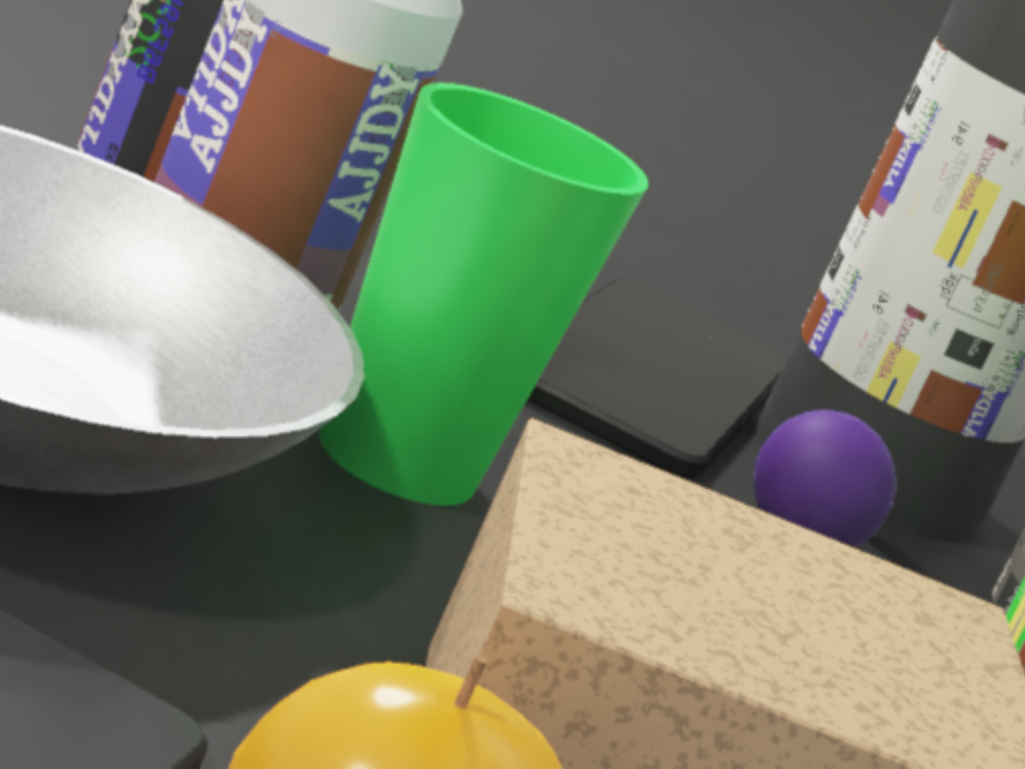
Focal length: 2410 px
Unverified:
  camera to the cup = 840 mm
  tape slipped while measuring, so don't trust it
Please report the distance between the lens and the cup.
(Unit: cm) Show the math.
Real span ≈ 12.1 cm
Edges: (413, 500), (542, 112)
Apparent span = √((542 - 413)² + (500 - 112)²) = 409 px
Distance from the camera = focal length · real span / apparent span = 2410 · 12.1 / 409 = 71.3 cm
